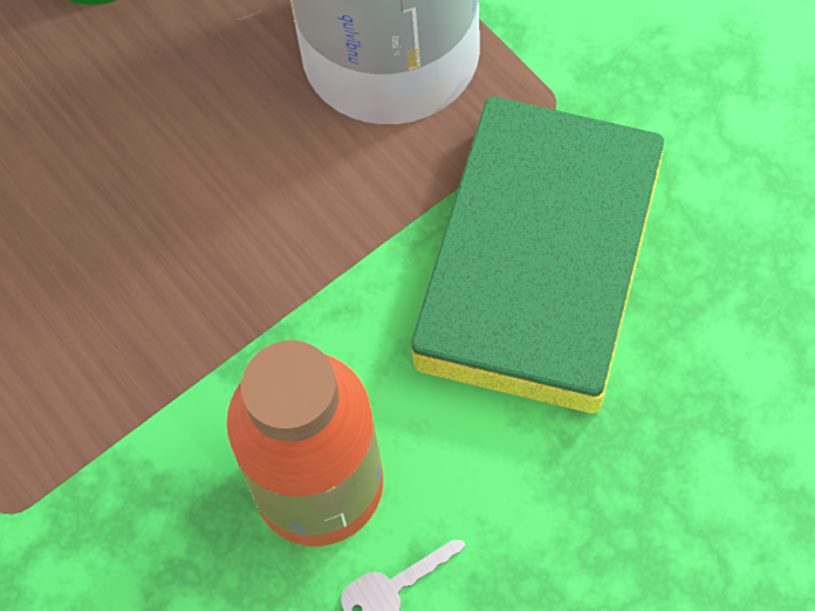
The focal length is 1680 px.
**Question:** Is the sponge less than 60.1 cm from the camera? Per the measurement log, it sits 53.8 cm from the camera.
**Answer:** Yes

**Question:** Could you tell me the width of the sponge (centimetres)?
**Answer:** 6.2

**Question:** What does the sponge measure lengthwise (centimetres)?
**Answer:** 9.7

